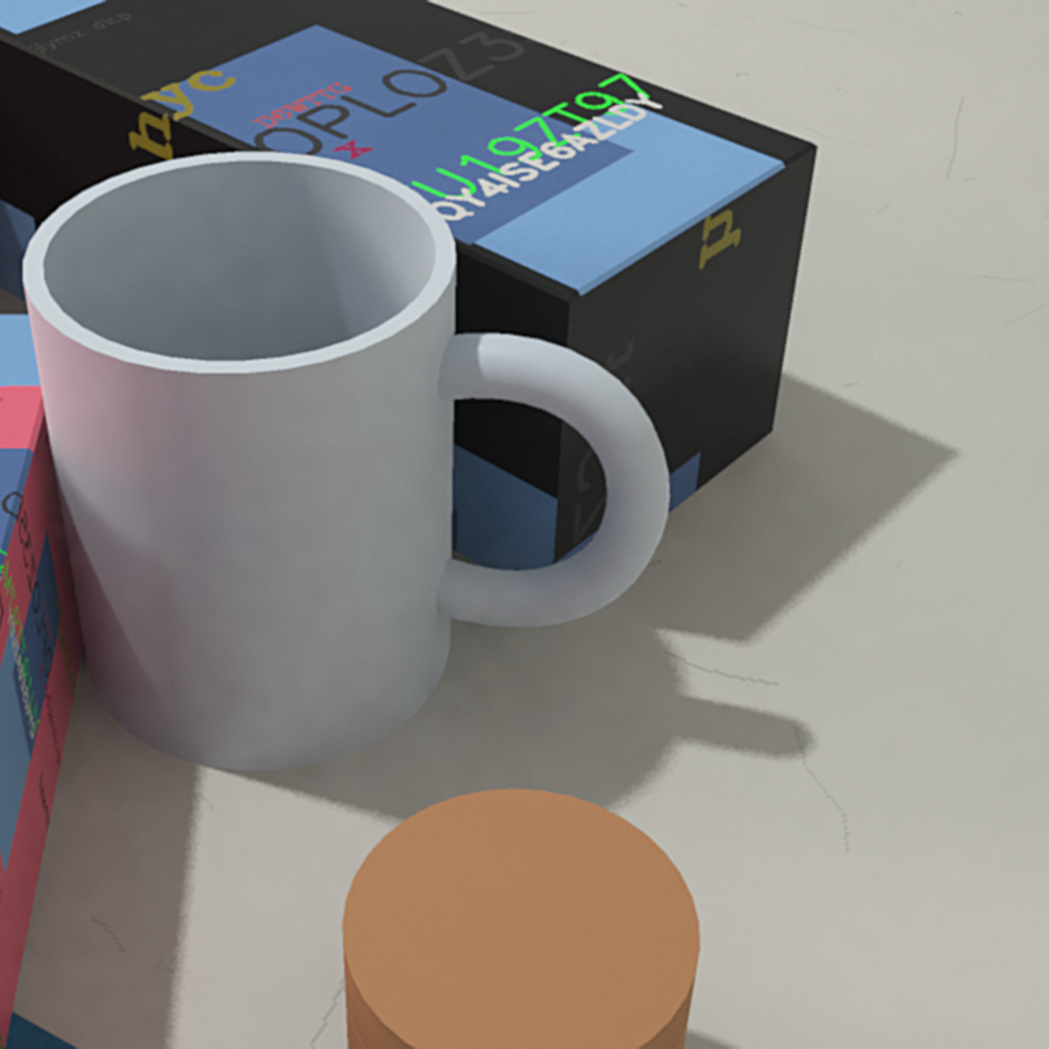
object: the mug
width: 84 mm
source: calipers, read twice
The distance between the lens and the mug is 233 mm.
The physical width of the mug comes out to 84 mm.
